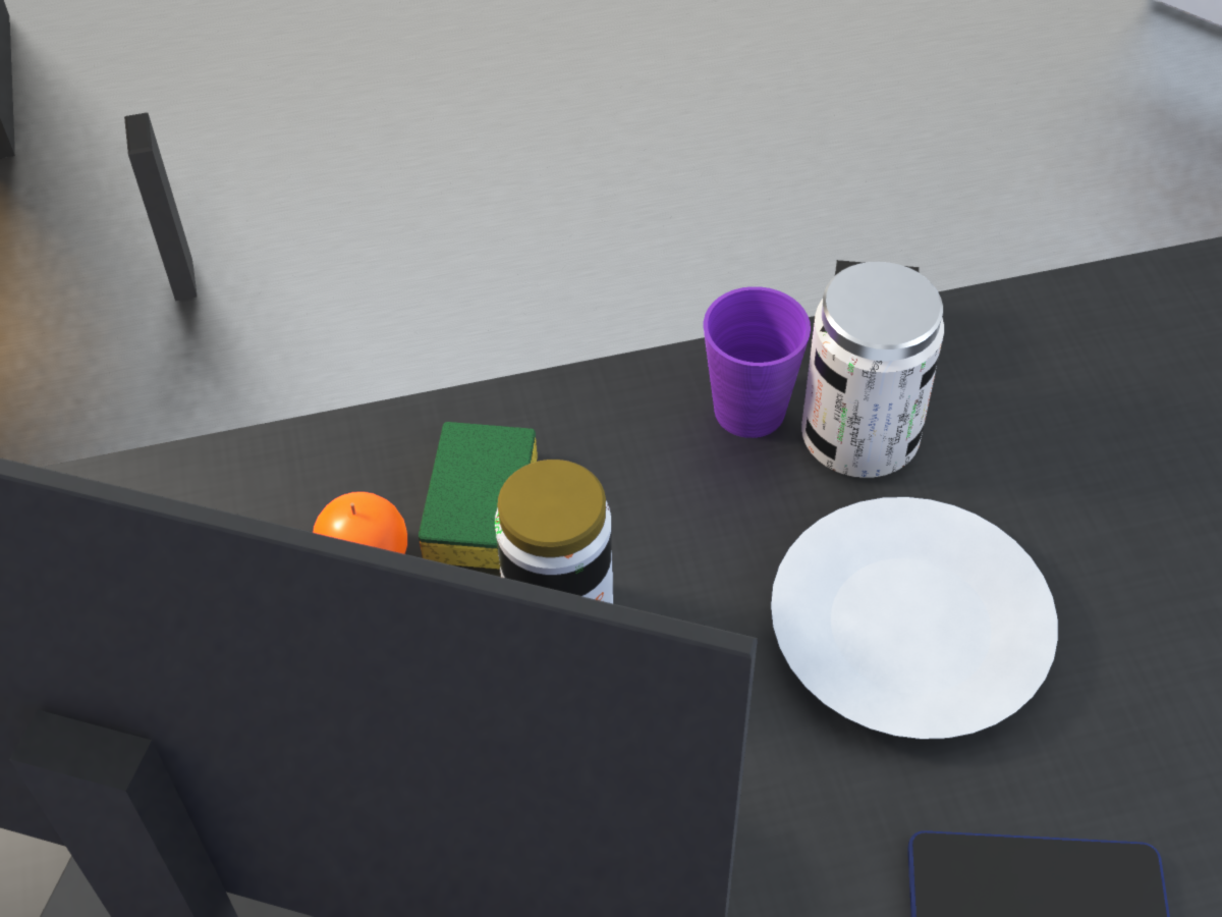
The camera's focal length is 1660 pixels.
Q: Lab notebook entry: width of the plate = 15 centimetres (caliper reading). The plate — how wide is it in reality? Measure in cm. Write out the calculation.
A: True span = 15.0 cm (as stated)
There's nothing to calculate: the width is 15.0 cm.
